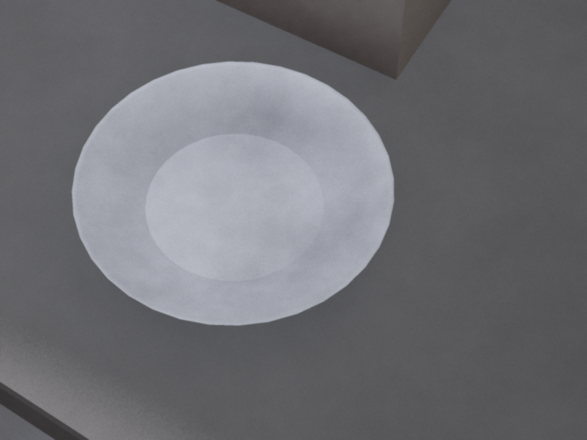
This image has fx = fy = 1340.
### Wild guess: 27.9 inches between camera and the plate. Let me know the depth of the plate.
29.8 inches or so.

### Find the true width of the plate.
Around 6.9 inches, I'd say.

